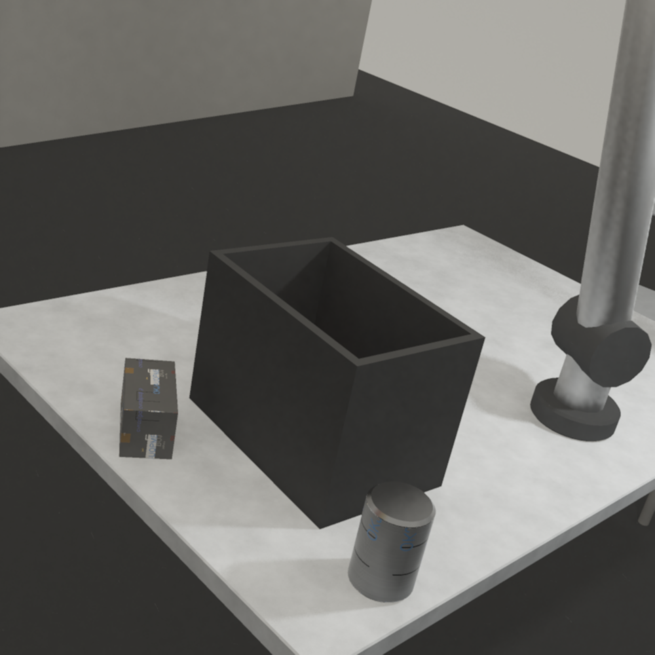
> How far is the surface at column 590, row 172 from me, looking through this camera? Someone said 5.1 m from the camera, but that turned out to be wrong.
Around 5.577 m.
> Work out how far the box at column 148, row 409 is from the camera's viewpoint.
Around 1.117 m.
